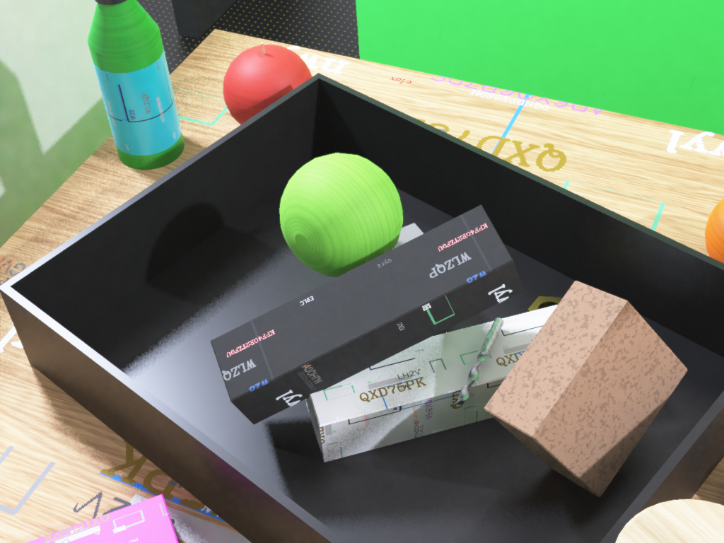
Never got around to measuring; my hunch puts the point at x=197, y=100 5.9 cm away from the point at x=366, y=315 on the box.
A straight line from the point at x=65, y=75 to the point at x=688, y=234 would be 61.2 cm long.
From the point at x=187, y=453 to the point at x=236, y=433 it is 7 cm.
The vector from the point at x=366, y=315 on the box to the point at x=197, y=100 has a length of 39.6 cm.
